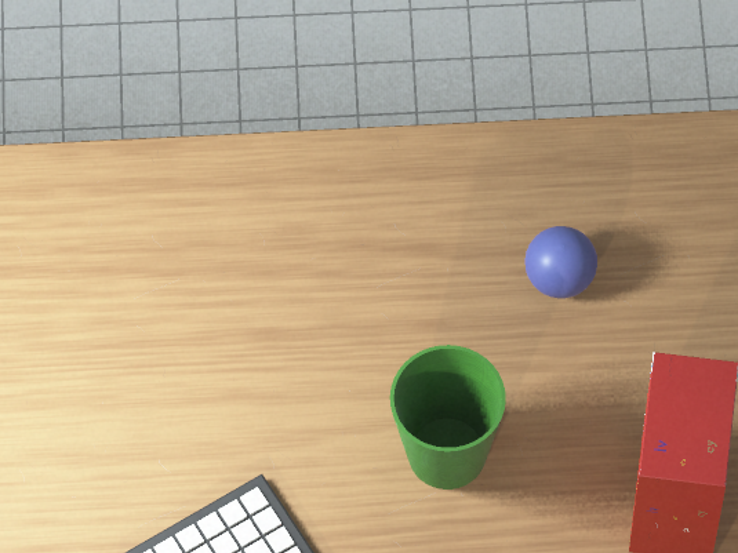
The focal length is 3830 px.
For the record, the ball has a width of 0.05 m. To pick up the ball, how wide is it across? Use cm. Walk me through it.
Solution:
Actual span = 5.0 cm (given)
No estimate is needed, so the answer is 5.0 cm.
